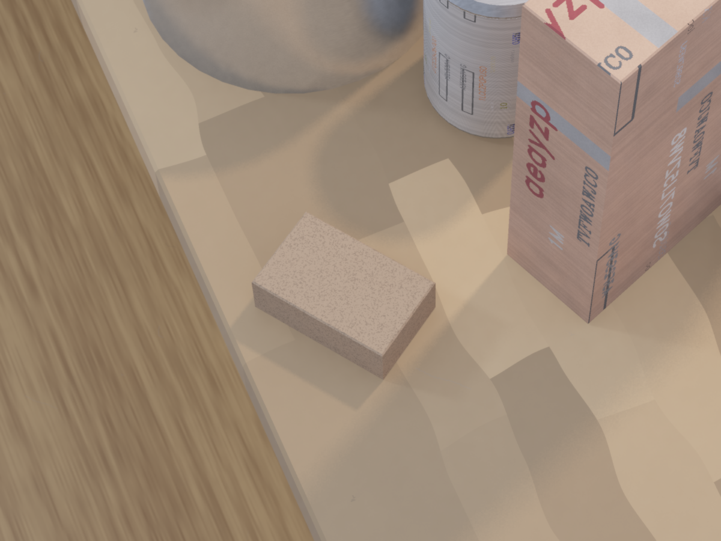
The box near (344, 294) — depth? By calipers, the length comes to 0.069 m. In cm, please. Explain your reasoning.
Actual size: about 6.9 cm (given)
Edges: (273, 253), (415, 334)
Size in pixels = sqrt((415 - 273)^2 + (334 - 253)^2) = 163 px
Focal length: about 2140 px
Distance from the camera = focal length * actual size / size in pixels = 2140 * 6.9 / 163 = 90.6 cm
